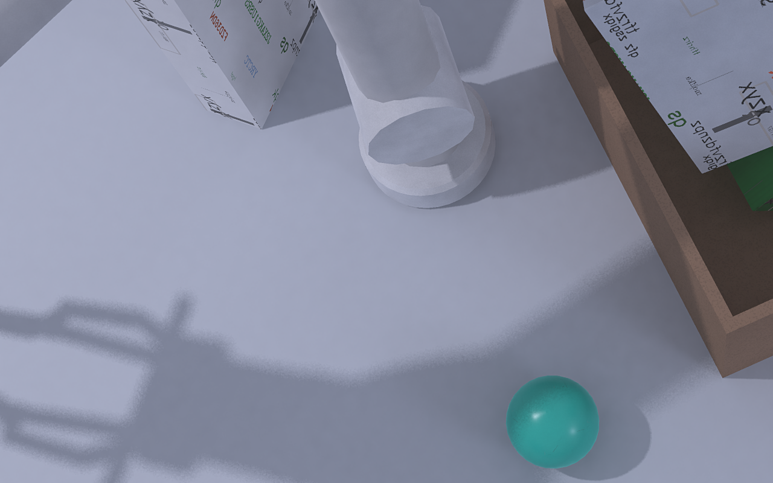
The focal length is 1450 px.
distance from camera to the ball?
100.9 cm
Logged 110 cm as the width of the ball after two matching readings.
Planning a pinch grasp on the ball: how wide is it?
I think there's been a mix-up: it looks like 6.5 cm, not 110 cm.
